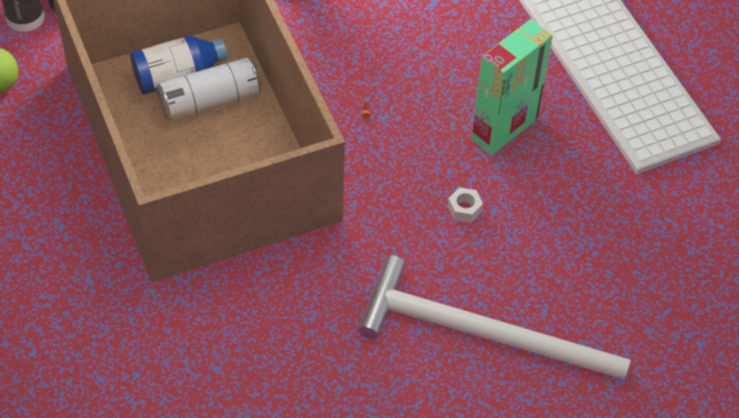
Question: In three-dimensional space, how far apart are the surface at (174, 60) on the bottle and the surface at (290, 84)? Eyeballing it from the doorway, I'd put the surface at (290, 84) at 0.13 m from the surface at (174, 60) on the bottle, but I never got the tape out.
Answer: I'd say 0.18 m.

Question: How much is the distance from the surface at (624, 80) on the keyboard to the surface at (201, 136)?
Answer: 0.59 m

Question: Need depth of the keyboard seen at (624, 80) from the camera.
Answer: Depth: 2.17 m.

